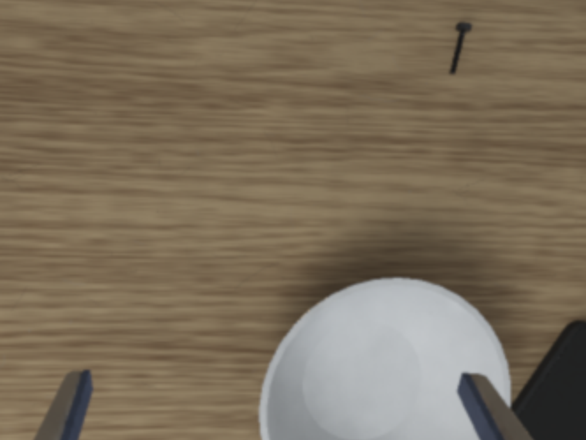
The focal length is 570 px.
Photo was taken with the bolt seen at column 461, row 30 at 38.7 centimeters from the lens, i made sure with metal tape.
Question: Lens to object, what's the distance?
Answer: 38.7 centimeters.

